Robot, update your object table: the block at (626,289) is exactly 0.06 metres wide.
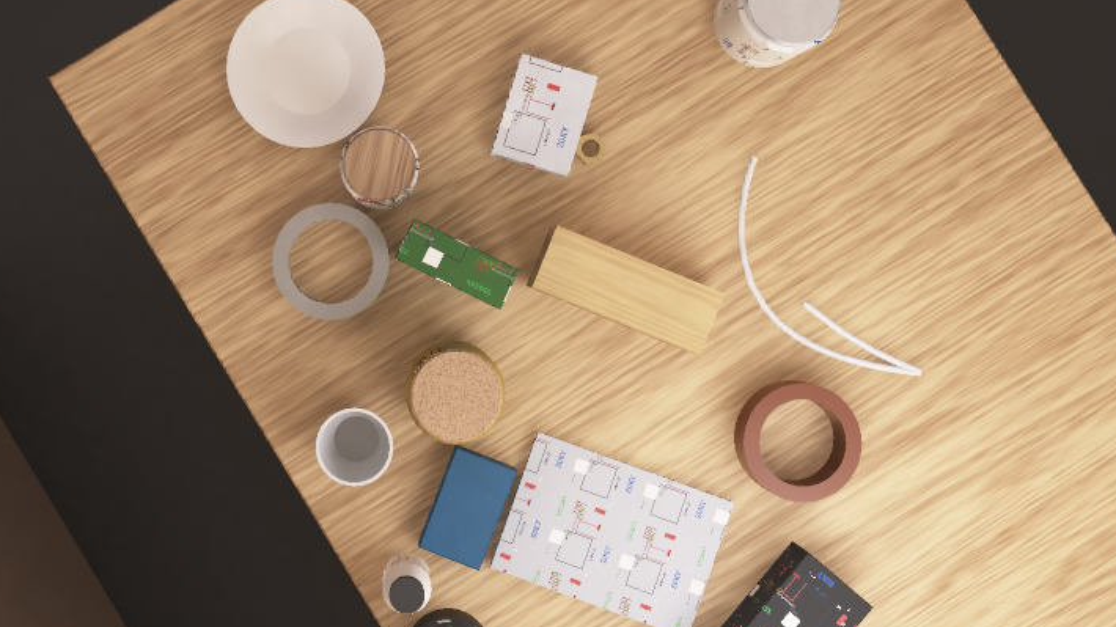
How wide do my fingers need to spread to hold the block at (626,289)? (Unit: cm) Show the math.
Real size ≈ 6.0 cm (your figure)
There's nothing to calculate: the width is 6.0 cm.
